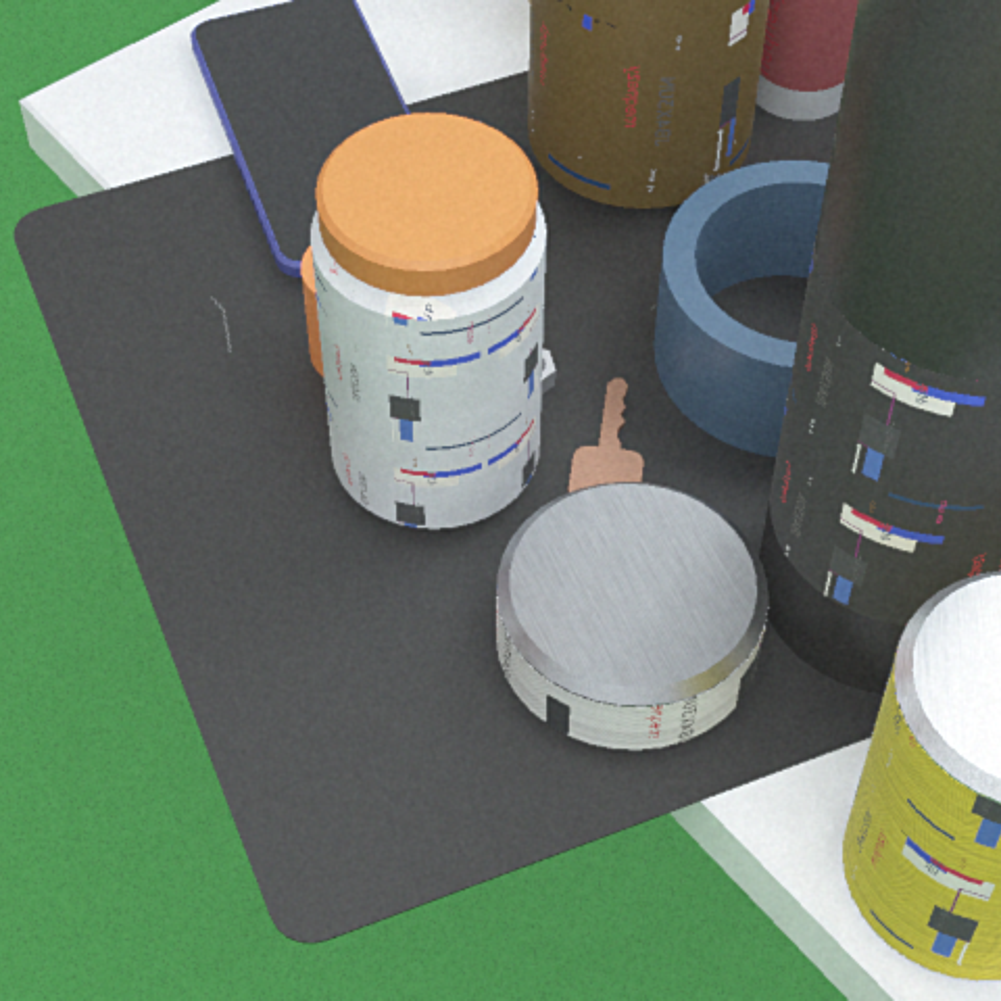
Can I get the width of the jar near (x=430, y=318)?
0.069 metres.

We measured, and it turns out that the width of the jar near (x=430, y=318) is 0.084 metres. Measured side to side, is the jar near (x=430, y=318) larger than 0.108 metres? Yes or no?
No.

